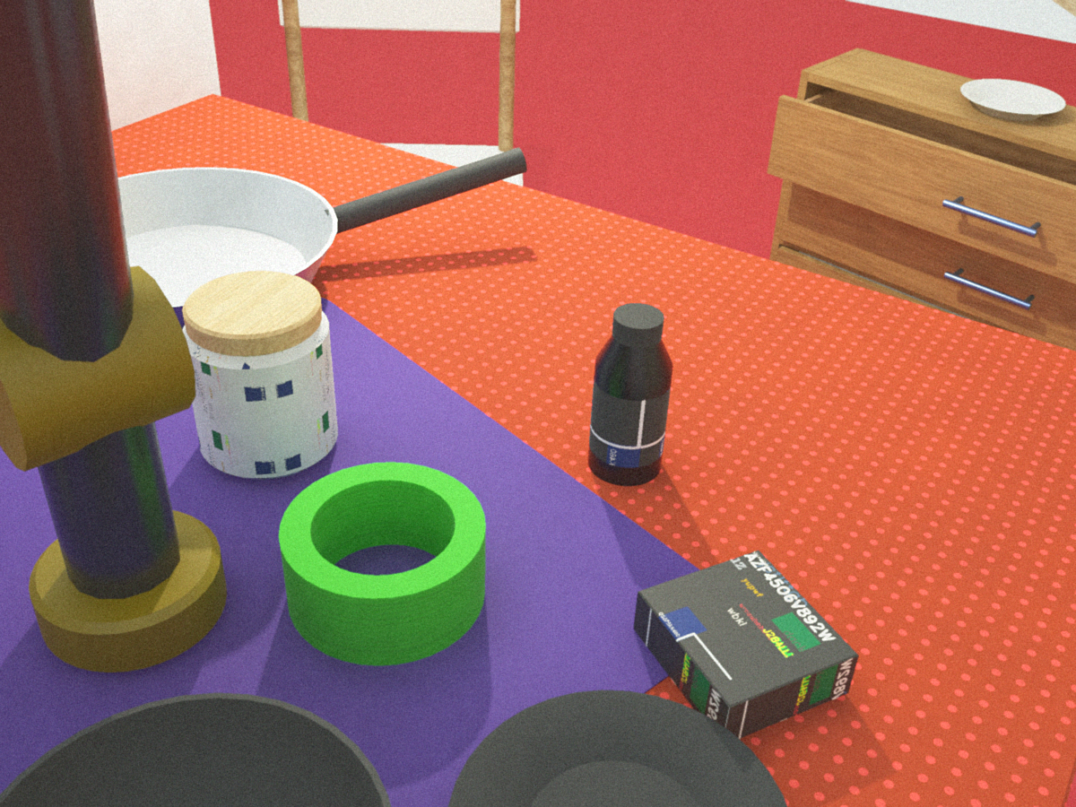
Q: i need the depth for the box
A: About 55.7 cm
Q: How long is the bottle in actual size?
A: About 11.6 cm
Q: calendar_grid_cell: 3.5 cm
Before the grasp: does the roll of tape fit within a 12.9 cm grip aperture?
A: Yes
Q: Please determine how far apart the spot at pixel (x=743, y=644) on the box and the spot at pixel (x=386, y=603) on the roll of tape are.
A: About 17.8 cm
